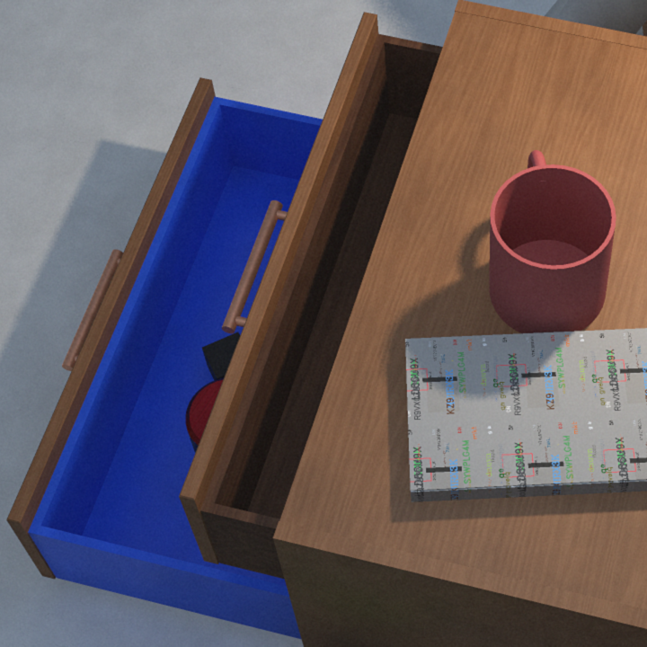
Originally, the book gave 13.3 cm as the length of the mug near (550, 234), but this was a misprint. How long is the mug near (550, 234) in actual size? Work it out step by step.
Distance from the camera ≈ 117.1 cm
Endpoints: (541, 332), (558, 166)
Apparent size = √((558 - 541)² + (332 - 166)²) = 167 px
Focal length ≈ 1600 px
Physical size = distance from the camera × apparent size / focal length = 117.1 × 167 / 1600 = 12.2 cm
